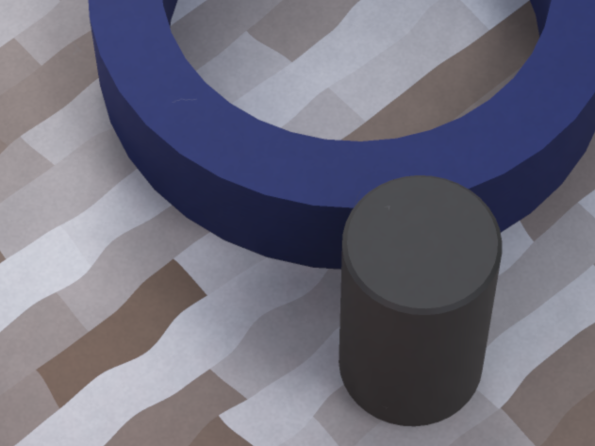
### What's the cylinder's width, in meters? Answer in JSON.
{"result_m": 0.026}

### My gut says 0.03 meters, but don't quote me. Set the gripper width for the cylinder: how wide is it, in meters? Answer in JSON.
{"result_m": 0.026}

